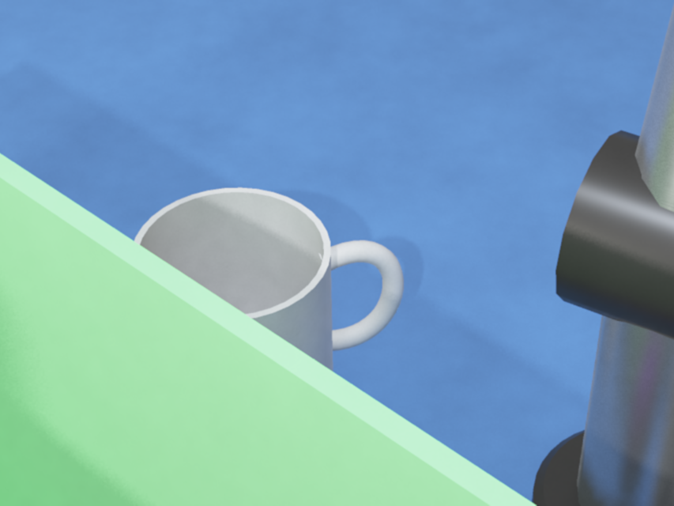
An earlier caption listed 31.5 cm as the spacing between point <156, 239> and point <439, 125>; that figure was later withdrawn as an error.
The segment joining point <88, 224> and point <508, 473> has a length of 28 cm.
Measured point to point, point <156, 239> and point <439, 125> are 25.2 cm apart.
